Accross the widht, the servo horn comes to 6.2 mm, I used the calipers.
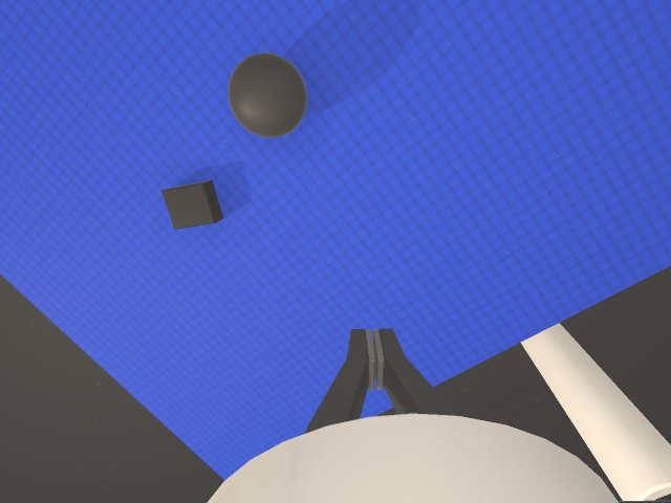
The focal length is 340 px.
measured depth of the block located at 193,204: 349 mm.
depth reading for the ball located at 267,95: 264 mm.
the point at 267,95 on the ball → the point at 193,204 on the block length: 145 mm.
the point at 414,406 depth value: 93 mm.
